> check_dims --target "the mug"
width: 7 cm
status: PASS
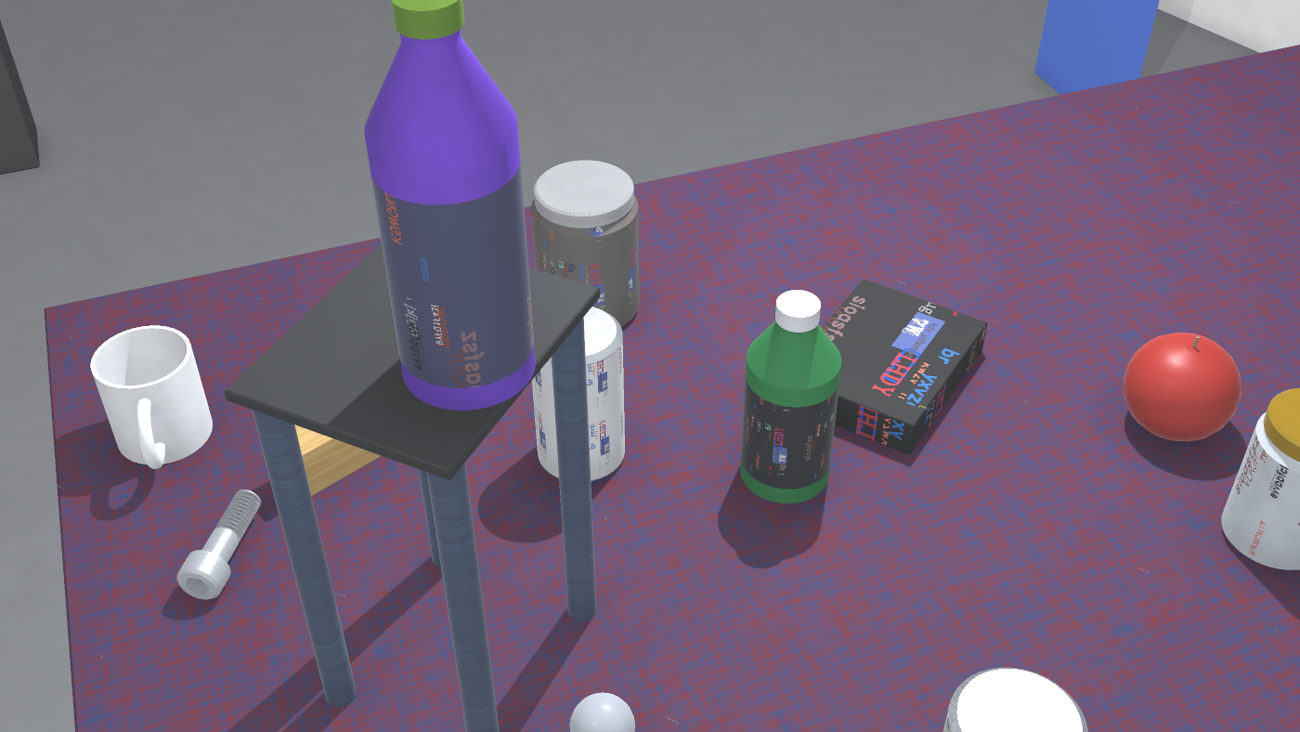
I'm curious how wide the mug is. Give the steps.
Real size ~ 7.0 cm (your figure)
There's nothing to calculate: the width is 7.0 cm.
